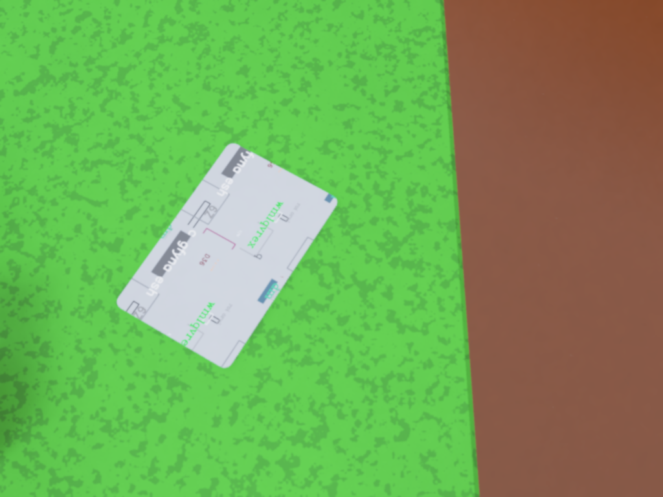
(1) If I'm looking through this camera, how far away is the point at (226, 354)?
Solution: 45.3 cm, roughly.
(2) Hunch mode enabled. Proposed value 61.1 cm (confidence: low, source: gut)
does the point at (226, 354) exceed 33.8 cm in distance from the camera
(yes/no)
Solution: Yes
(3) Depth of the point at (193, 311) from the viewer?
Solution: I'd estimate 46 cm.
